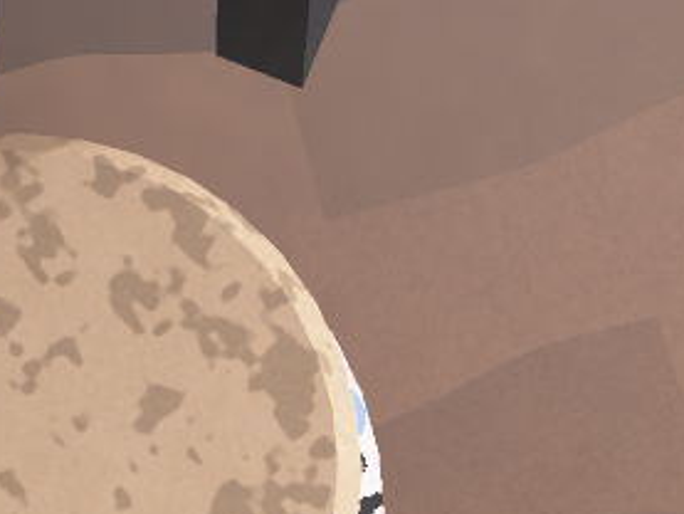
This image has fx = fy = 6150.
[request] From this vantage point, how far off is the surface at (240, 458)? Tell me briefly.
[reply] Around 496 millimeters.
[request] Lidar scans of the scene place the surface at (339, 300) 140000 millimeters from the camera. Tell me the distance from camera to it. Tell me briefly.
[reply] It looks closer to 623 millimeters, so I'd double-check that 140000 millimeters.
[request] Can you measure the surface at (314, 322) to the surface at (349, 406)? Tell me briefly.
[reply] Just about 7 millimeters.
